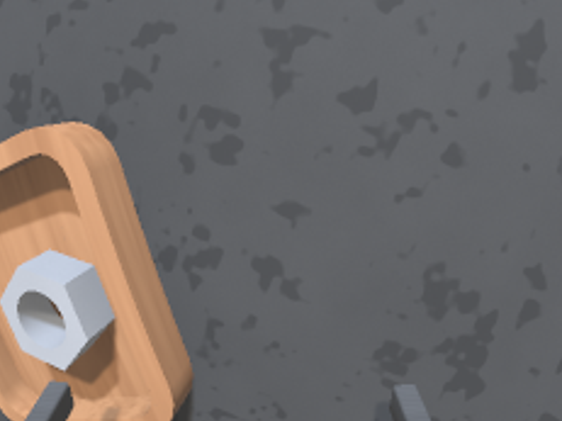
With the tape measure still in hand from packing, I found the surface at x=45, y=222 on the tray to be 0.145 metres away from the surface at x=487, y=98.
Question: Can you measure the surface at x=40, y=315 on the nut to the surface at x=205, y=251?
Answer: 0.069 metres

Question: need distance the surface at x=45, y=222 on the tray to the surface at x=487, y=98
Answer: 0.145 metres

